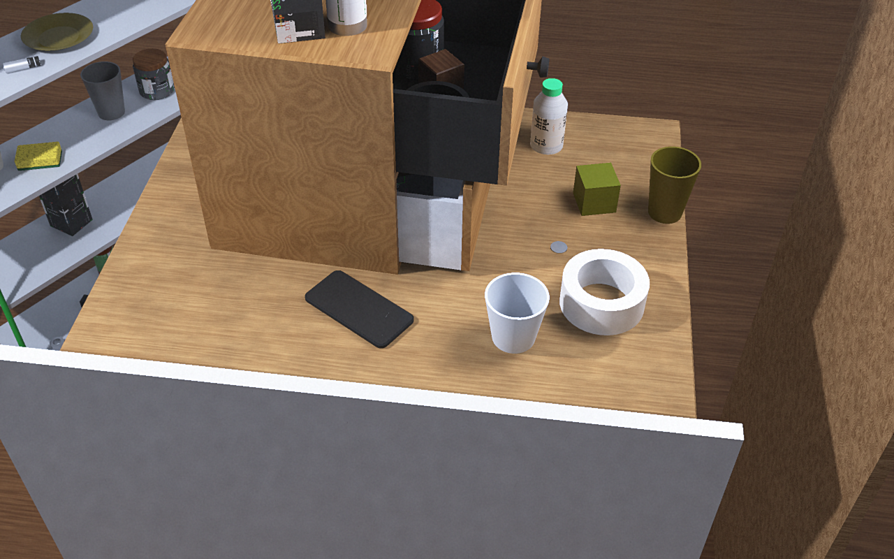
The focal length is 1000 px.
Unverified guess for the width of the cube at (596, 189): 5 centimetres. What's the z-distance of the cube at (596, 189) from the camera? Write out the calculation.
Physical size ≈ 7.1 cm
Opposite edges: (573, 191), (620, 186)
Size in pixels = sqrt((620 - 573)^2 + (191 - 186)^2) = 47 px
Depth = focal length * physical size / size in pixels = 1000 * 7.1 / 47 = 151.1 cm
